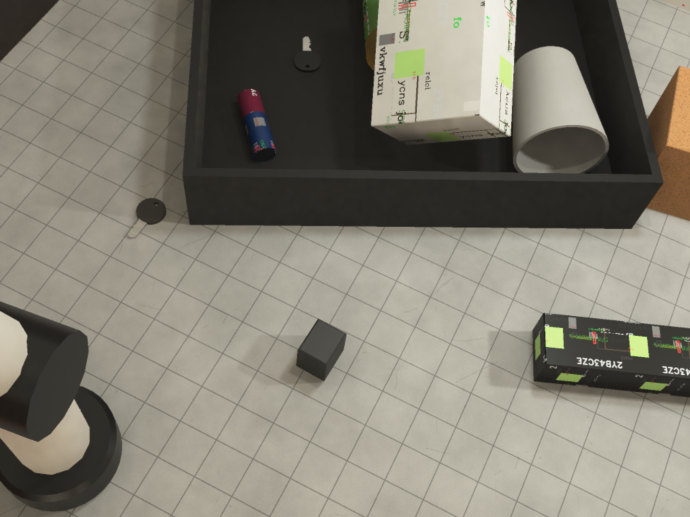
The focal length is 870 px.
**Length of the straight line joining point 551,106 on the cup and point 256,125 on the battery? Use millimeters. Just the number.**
263

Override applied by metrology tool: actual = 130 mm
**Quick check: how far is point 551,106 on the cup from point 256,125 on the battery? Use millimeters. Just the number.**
130

